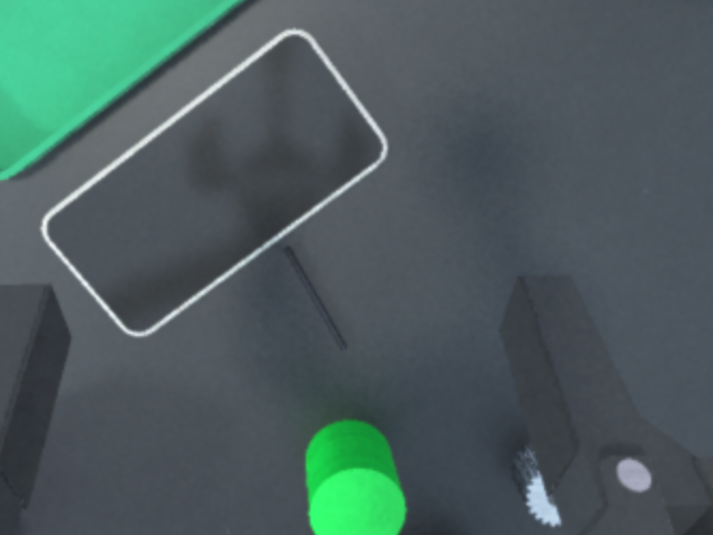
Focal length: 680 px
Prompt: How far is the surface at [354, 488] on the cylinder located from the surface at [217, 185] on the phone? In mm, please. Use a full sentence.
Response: In the real scene, the surface at [354, 488] on the cylinder and the surface at [217, 185] on the phone are separated by 145 millimetres, point to point.

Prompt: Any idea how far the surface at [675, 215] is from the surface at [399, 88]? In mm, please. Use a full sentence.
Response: Going straight from the surface at [675, 215] to the surface at [399, 88] covers 144 millimetres.

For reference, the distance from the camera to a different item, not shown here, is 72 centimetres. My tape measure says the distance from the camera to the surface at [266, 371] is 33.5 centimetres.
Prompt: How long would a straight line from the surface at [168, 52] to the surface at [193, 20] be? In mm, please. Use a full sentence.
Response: The Euclidean distance from the surface at [168, 52] to the surface at [193, 20] measures 22 millimetres.

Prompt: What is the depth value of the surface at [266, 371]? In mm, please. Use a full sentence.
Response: Along the camera's viewing axis, the surface at [266, 371] is 335 millimetres out.

